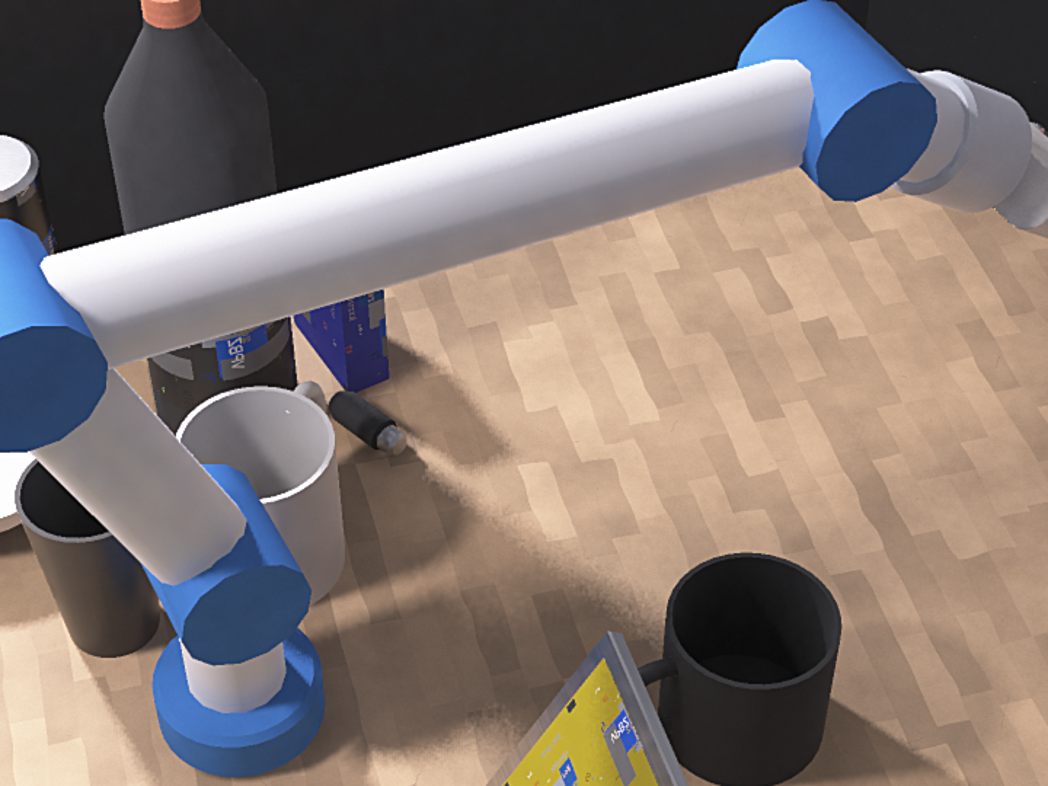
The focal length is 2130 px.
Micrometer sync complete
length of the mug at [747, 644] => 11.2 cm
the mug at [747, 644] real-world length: 11.2 cm
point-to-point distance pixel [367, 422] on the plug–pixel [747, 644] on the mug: 24.7 cm
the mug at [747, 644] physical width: 7.9 cm
